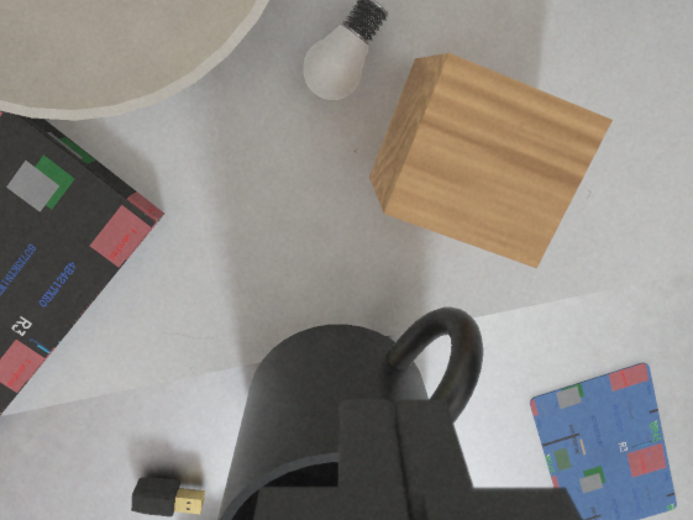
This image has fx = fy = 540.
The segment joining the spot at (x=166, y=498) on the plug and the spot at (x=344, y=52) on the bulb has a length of 20 centimetres.
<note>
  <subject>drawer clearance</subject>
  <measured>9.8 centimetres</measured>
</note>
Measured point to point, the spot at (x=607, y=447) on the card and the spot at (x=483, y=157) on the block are 17.5 centimetres apart.
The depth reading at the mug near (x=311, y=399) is 17.7 centimetres.
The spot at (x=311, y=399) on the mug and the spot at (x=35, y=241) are 11.9 centimetres apart.
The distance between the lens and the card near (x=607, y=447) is 25.3 centimetres.
